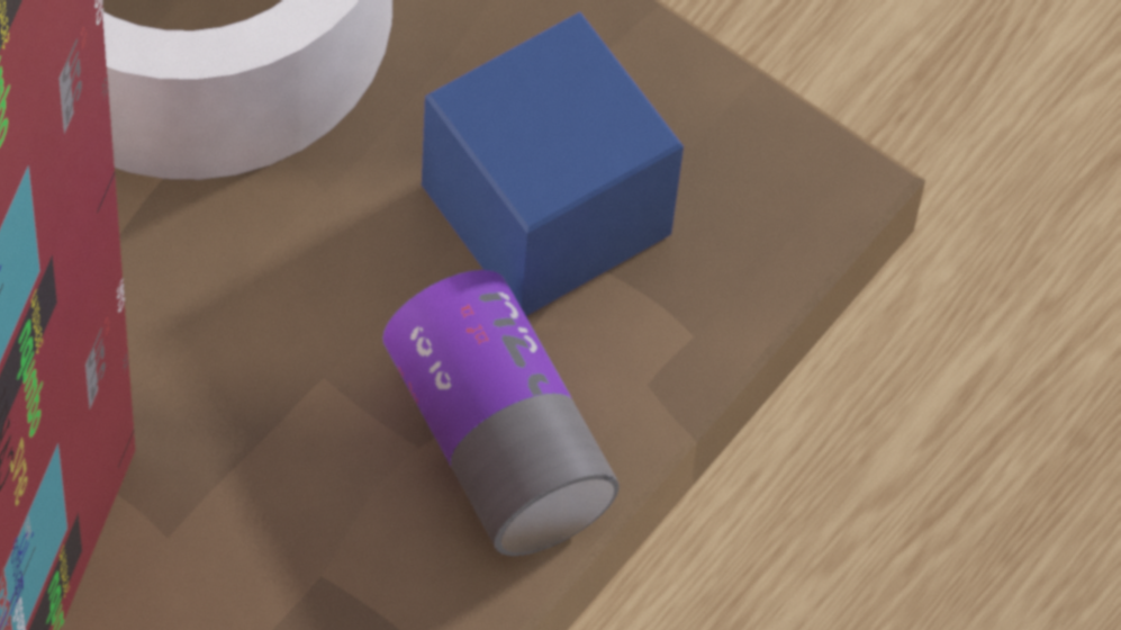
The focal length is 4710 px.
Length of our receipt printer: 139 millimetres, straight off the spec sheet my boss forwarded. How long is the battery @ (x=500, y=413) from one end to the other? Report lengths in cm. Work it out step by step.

Depth ≈ 111.9 cm
Edges: (430, 287), (569, 537)
Apparent size = √((569 - 430)² + (537 - 287)²) = 286 px
Actual size = depth × apparent size / focal length = 111.9 × 286 / 4710 = 6.8 cm
